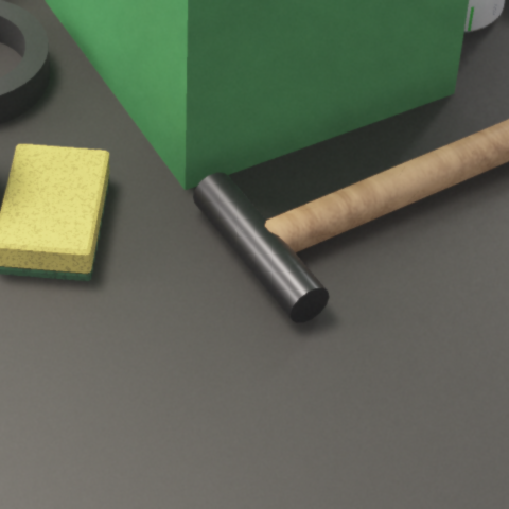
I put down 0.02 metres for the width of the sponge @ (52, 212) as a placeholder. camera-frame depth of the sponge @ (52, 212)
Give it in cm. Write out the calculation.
Physical span ≈ 6.0 cm
Opposite edges: (3, 203), (100, 221)
Span in the image = √((100 - 3)² + (221 - 203)²) = 99 px
Focal length ≈ 1810 px
Depth = focal length · physical span / span in the image = 1810 · 6.0 / 99 = 109.7 cm
